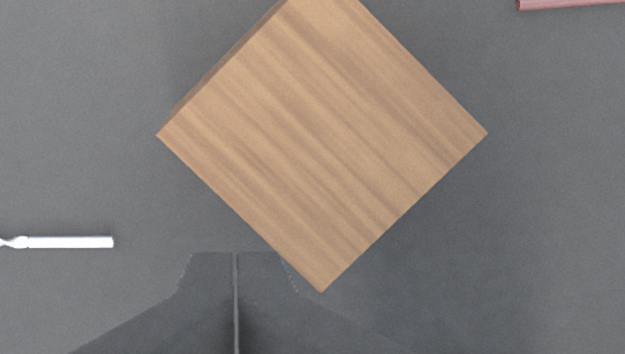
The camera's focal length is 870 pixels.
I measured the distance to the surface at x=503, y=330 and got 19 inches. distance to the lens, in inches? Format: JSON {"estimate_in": 19}
